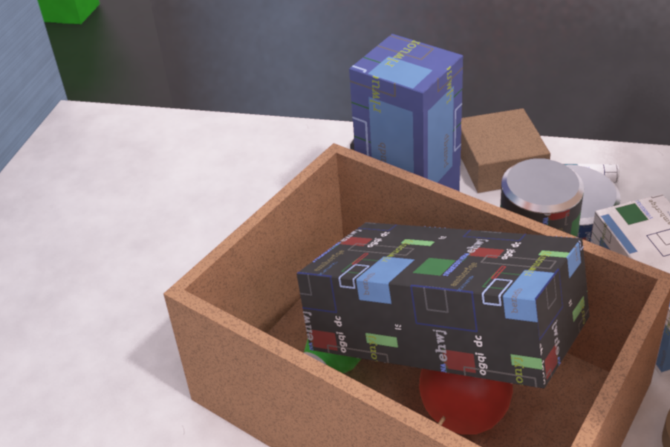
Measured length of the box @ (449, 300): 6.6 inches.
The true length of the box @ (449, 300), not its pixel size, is 6.6 inches.
